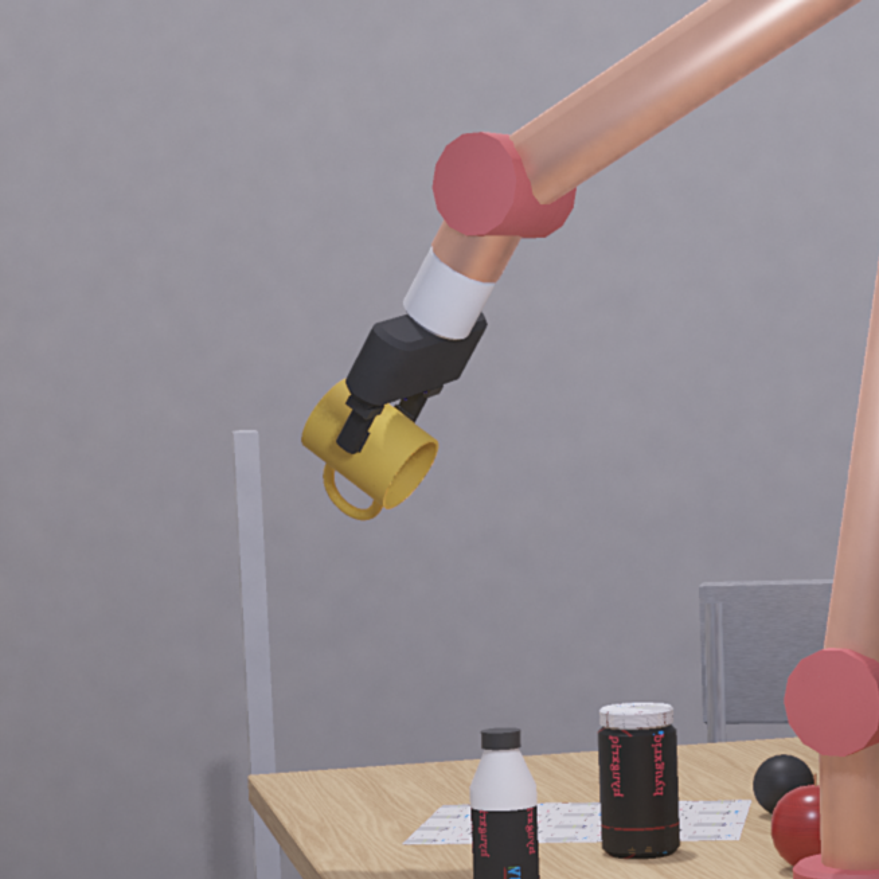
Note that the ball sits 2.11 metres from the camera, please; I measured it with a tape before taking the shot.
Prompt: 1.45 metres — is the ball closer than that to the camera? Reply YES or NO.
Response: NO

